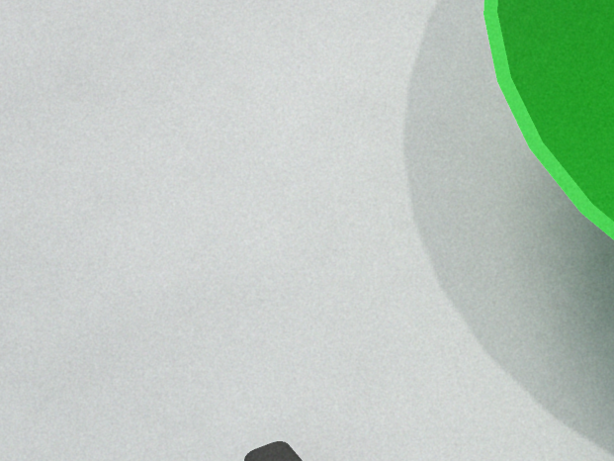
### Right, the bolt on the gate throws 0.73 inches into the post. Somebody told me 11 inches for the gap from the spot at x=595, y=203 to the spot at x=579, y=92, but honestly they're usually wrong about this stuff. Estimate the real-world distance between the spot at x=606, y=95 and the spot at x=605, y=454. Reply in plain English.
The distance is about 3.6 inches.

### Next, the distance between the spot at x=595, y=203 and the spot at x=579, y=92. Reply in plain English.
About 2.2 inches apart.

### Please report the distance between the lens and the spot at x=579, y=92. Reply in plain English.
I'd estimate 17.4 inches.

